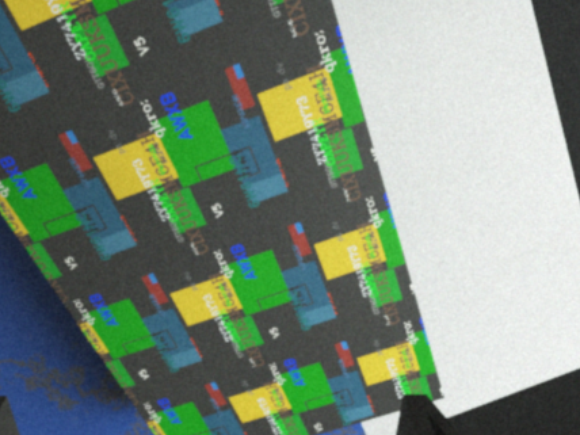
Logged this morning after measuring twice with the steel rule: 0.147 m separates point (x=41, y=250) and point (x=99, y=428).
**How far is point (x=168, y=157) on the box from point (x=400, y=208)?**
Straight line: 0.113 m.

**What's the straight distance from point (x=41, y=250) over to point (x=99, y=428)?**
0.147 m

